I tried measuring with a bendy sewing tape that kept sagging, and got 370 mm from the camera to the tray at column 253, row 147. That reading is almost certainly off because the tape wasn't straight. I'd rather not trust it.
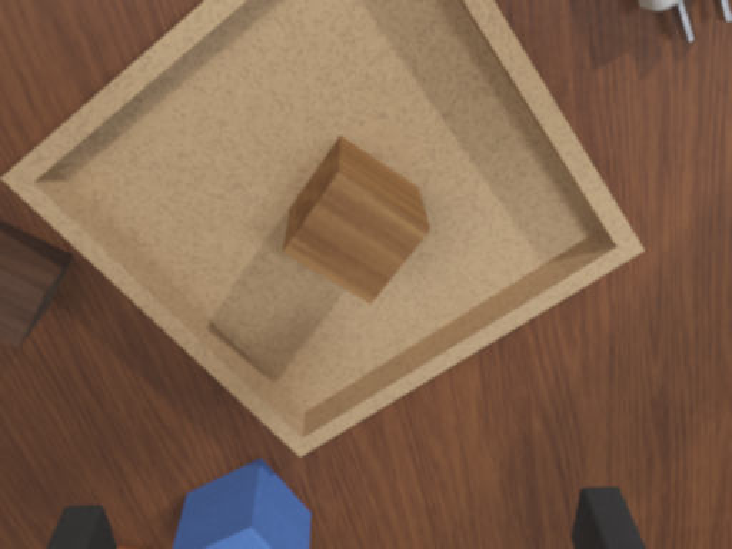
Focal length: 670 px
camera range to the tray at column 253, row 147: 243 mm.
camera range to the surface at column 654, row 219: 264 mm.
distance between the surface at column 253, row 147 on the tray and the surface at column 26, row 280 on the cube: 93 mm.
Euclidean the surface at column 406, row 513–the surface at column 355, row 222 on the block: 185 mm.
